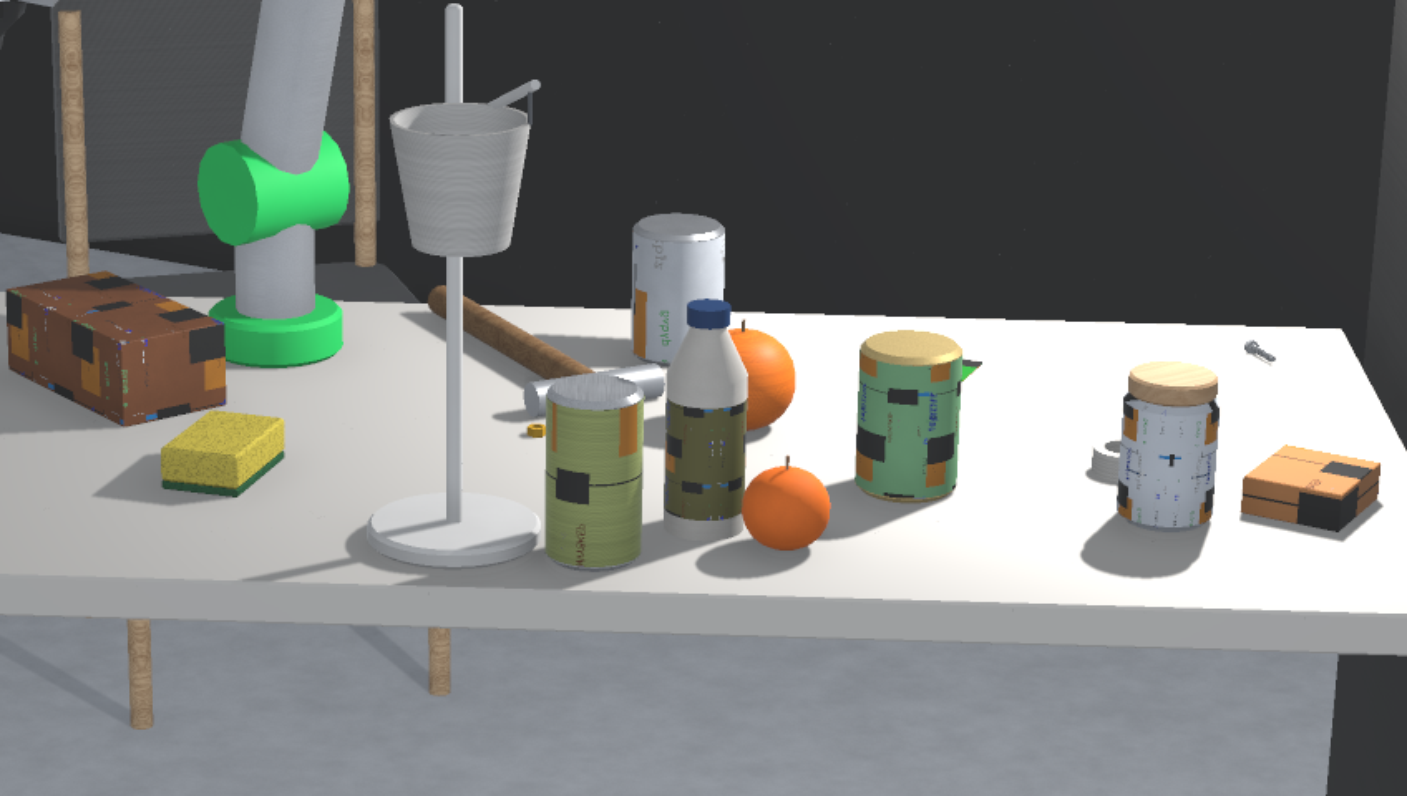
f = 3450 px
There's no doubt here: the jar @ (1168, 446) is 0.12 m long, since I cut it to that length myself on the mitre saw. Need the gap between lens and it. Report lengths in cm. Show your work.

Physical size = 12.0 cm (as stated)
Edges: (1162, 531), (1174, 363)
Size in pixels = √((1174 − 1162)² + (531 − 363)²) = 168 px
Depth = focal length × physical size / size in pixels = 3450 × 12.0 / 168 = 246.4 cm
